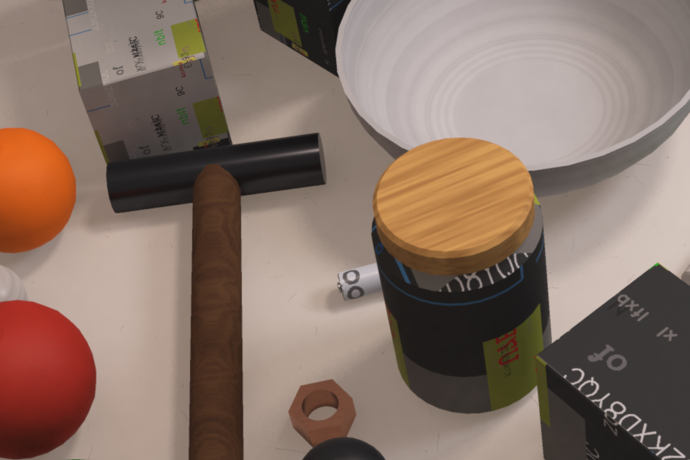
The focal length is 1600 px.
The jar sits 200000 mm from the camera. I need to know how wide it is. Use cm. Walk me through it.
200000 mm can't be right, so I'll go by the picture.
Distance from the camera ≈ 66.9 cm
Edges: (383, 291), (545, 259)
Size in the image = √((545 − 383)² + (291 − 259)²) = 165 px
True size = distance from the camera × size in the image / focal length = 66.9 × 165 / 1600 = 6.9 cm
